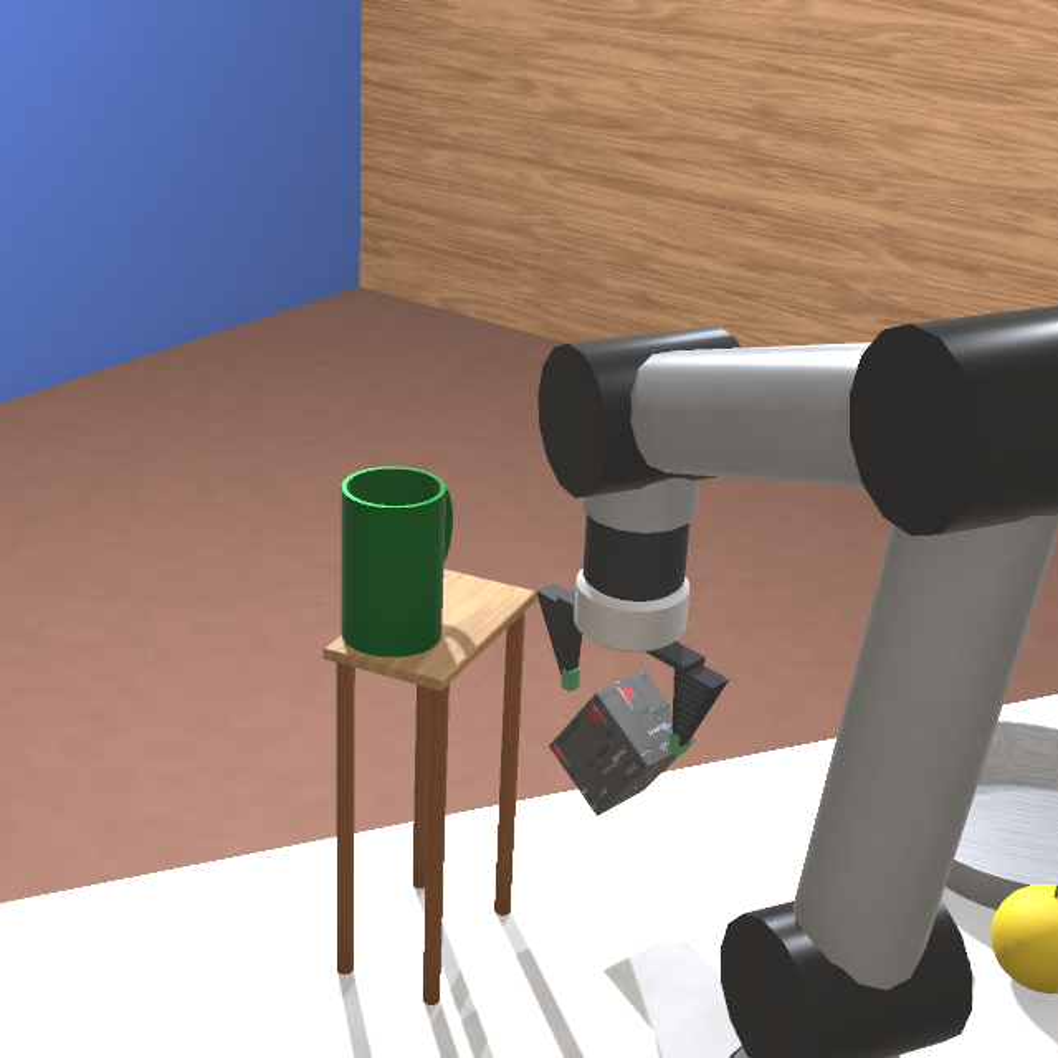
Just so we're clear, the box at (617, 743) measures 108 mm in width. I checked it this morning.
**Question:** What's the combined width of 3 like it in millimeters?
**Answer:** 324 mm.

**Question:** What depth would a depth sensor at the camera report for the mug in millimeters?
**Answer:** Approximately 1312 mm.

